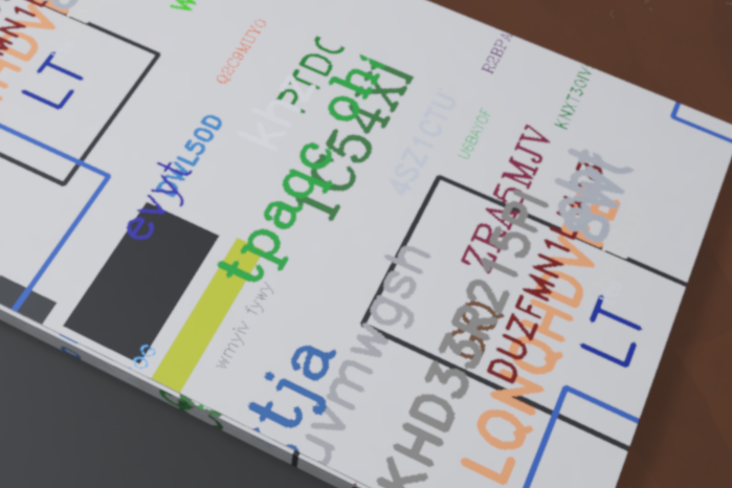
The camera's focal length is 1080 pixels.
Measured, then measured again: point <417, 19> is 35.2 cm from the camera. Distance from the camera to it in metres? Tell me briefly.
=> Along the camera's viewing axis, point <417, 19> is 0.352 m out.
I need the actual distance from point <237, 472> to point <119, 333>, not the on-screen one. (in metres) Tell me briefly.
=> A straight line from point <237, 472> to point <119, 333> would be 0.049 m long.
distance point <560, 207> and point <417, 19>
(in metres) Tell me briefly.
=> As the crow flies, point <560, 207> to point <417, 19> is 0.08 m.
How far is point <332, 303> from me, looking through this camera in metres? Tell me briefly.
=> Point <332, 303> is at a depth of 0.301 m.
